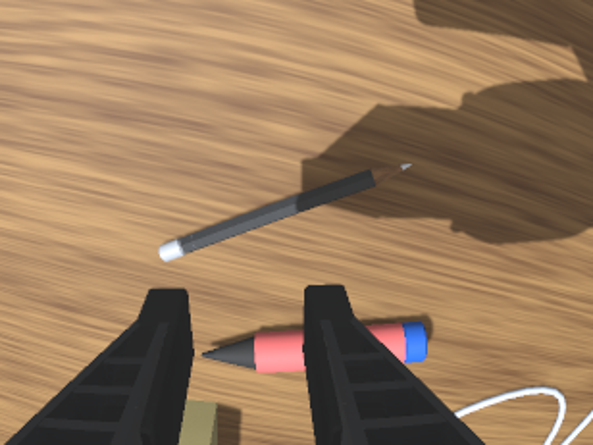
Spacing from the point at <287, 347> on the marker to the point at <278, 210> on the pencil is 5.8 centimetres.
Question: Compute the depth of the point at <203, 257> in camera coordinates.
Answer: That's 19.4 centimetres.

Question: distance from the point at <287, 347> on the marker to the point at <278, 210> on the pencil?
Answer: 5.8 centimetres

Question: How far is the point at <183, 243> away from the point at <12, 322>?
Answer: I get 10.6 centimetres.

